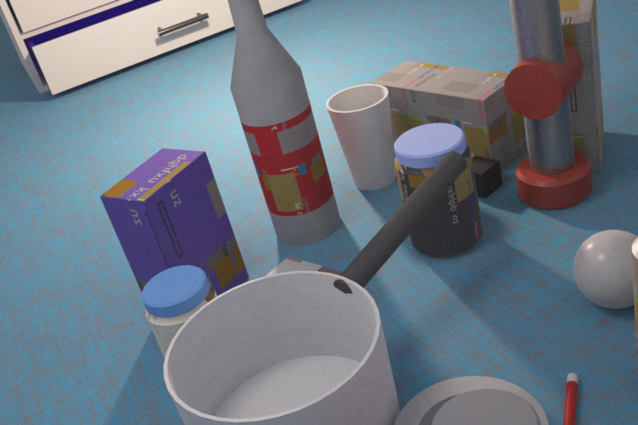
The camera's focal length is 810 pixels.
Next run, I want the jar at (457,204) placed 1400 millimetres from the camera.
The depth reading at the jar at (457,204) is 779 millimetres.
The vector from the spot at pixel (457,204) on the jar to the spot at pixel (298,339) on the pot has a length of 203 millimetres.
